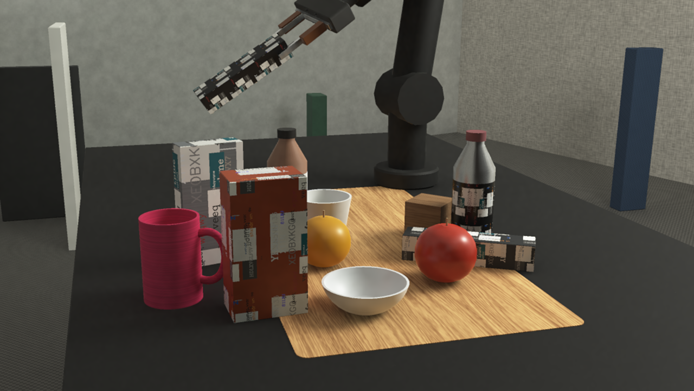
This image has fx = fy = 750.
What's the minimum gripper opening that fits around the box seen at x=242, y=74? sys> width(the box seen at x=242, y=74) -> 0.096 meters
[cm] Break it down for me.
Actual size ≈ 9.6 cm (as stated)
There's nothing to calculate: the width is 9.6 cm.
